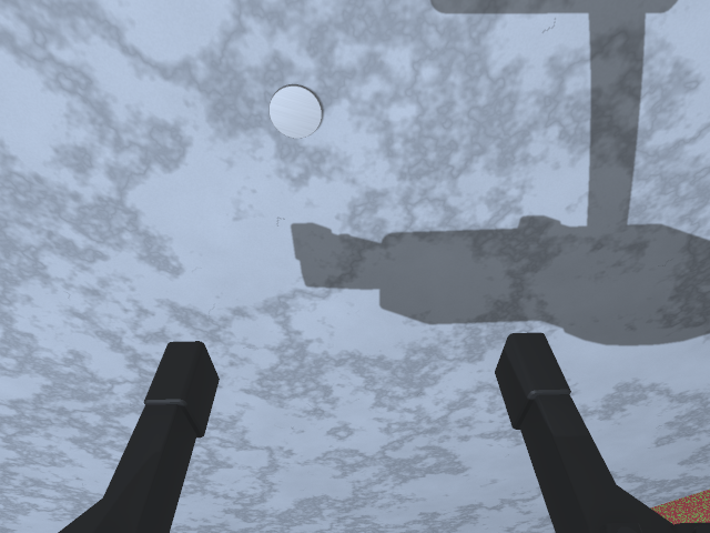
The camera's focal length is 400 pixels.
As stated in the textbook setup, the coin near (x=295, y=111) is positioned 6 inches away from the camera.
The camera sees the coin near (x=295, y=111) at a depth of 6 inches.
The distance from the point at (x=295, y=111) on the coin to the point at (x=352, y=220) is 2 inches.
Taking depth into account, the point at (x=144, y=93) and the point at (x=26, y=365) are 8 inches apart.
